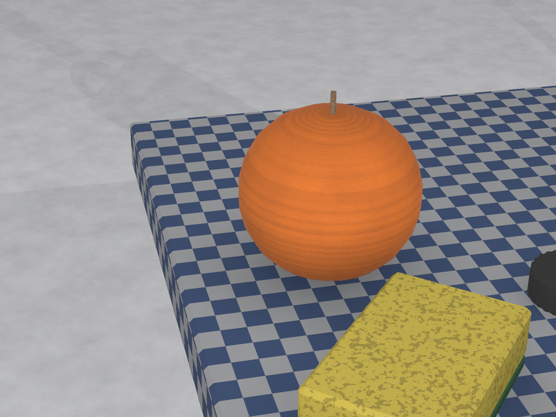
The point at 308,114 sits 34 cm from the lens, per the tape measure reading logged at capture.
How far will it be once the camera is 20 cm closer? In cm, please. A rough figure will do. 14 cm.
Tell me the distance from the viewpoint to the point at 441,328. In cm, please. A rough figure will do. Around 30 cm.
